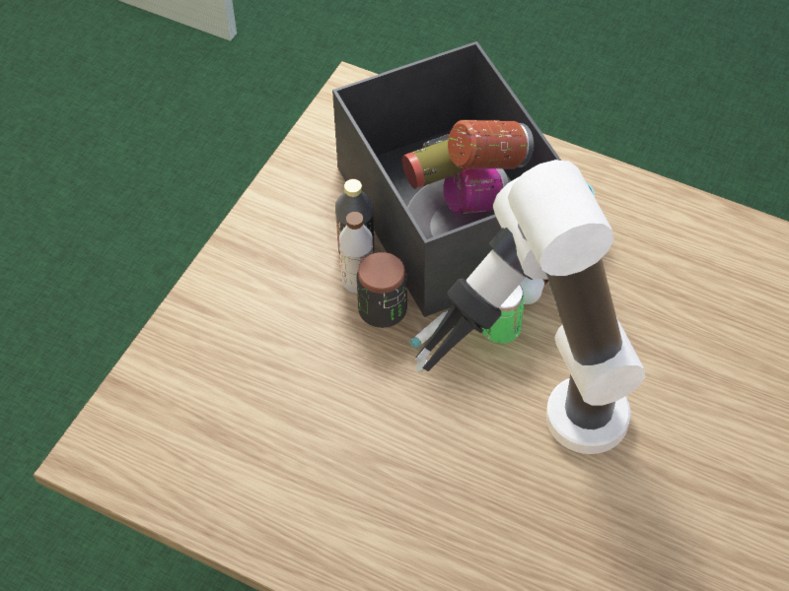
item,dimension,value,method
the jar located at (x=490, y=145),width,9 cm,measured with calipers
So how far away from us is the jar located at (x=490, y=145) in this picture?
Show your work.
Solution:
Actual size = 9.0 cm (from the question)
Edges: (490, 121), (490, 168)
Size in pixels = 168 − 121 = 47 px
Focal length ≈ 1390 px
Distance = focal length × actual size ÷ size in pixels = 1390 × 9.0 ÷ 47 = 266.2 cm
